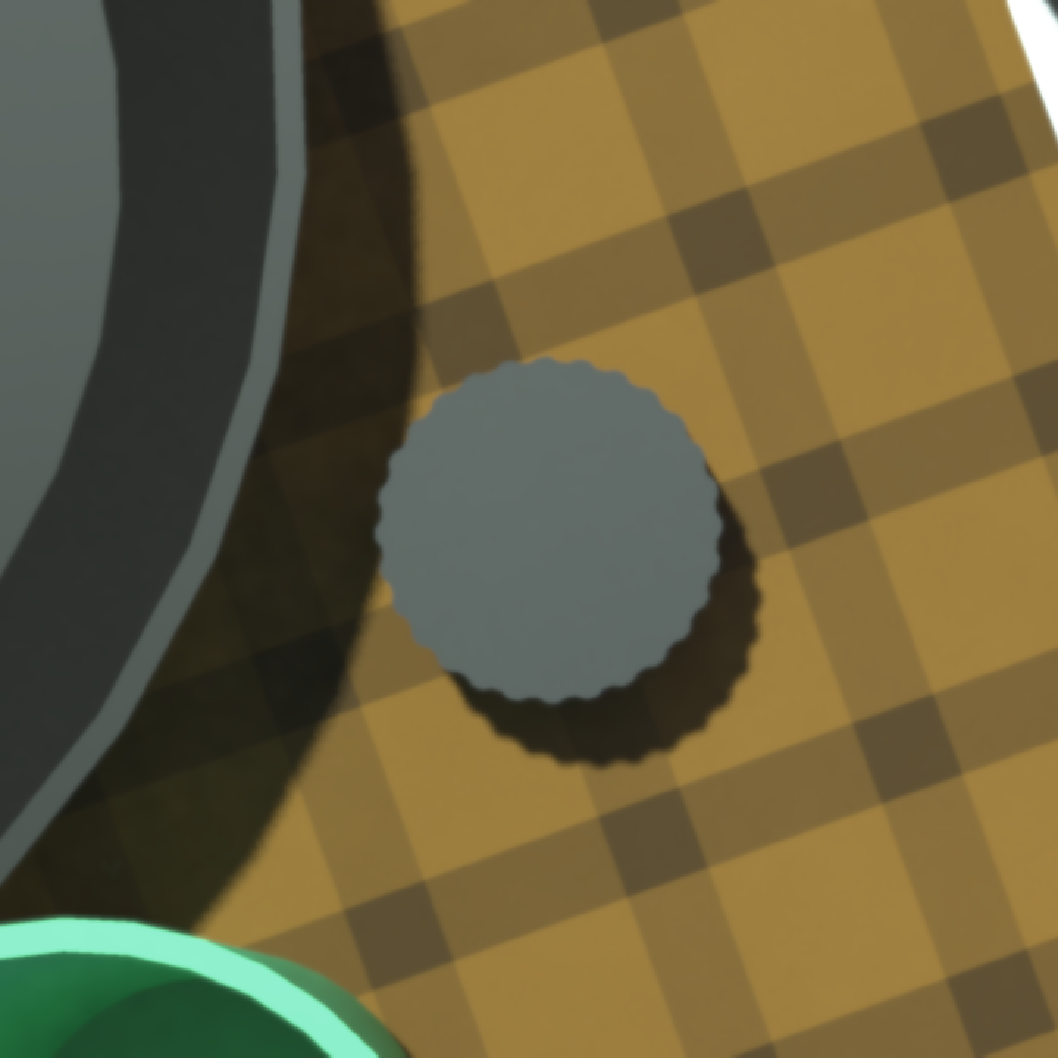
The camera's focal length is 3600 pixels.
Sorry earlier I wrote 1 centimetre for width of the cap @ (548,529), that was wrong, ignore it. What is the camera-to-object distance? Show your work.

Physical size ≈ 3.8 cm
Opposite edges: (391, 588), (705, 472)
Size in the image = √((705 - 391)² + (588 - 472)²) = 335 px
Distance from the camera = focal length × physical size / size in the image = 3600 × 3.8 / 335 = 40.8 cm
